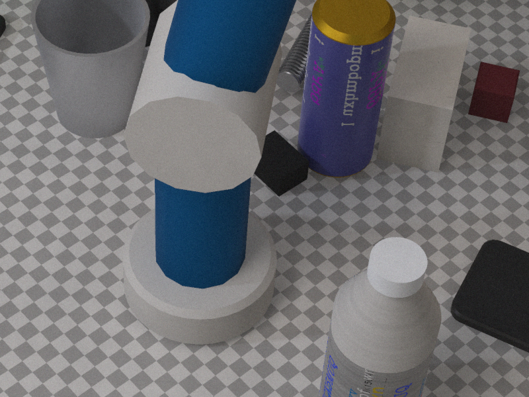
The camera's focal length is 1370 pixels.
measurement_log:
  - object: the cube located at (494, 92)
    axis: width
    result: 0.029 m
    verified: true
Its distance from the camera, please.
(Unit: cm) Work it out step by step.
Real span ≈ 2.9 cm (your figure)
Edge pixels: (474, 87), (514, 96)
Apparent span = √((514 - 474)² + (96 - 87)²) = 41 px
Depth = focal length · real span / apparent span = 1370 · 2.9 / 41 = 96.9 cm
